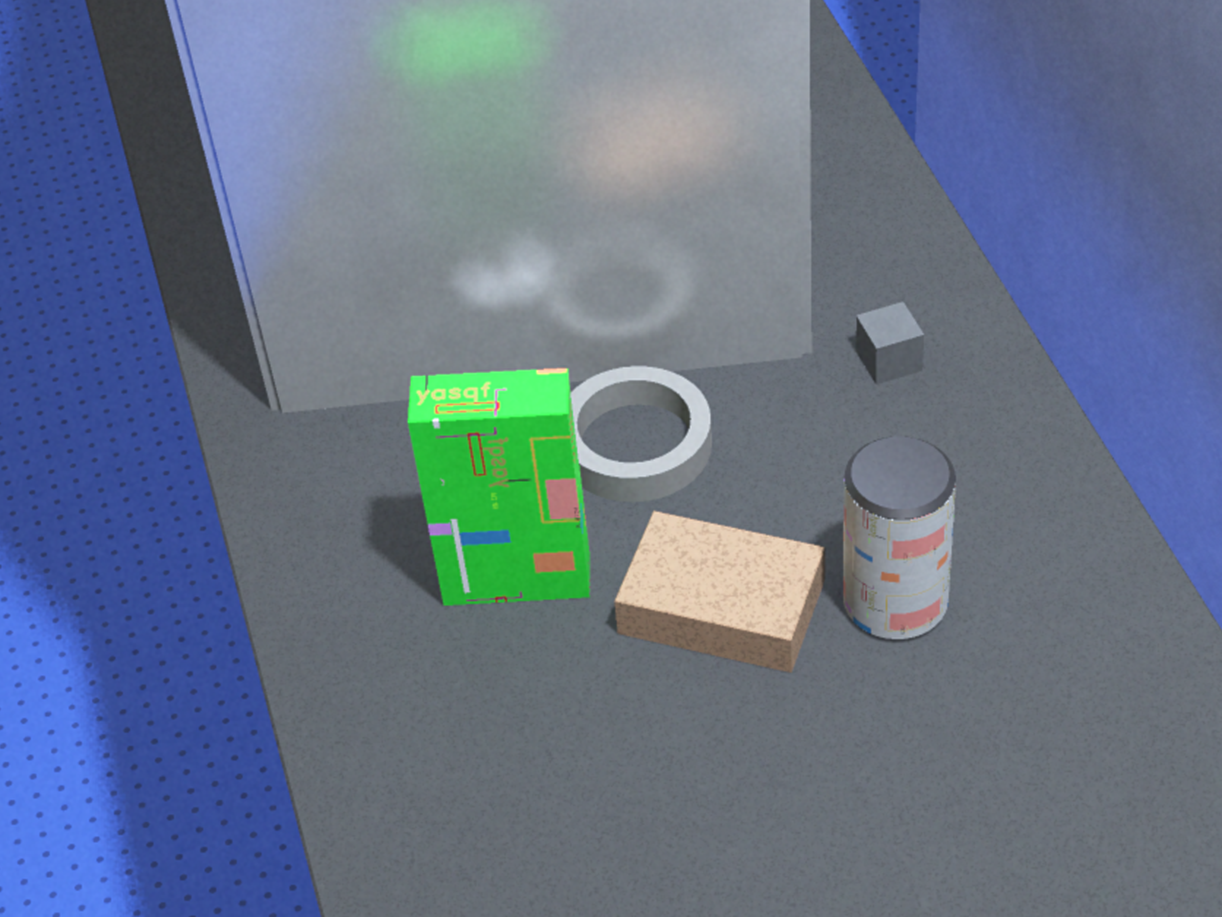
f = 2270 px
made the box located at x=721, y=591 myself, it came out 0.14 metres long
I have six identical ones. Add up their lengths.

That would be 0.84 metres.

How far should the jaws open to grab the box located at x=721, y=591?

0.1 metres wide.

